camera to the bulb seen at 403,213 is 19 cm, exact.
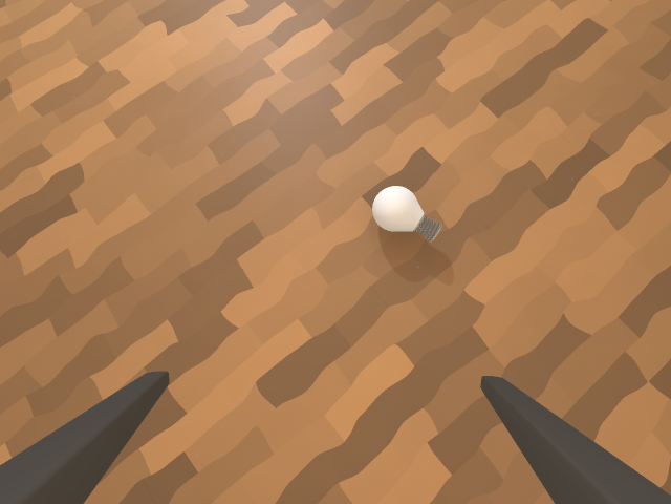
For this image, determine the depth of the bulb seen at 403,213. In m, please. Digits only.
0.19
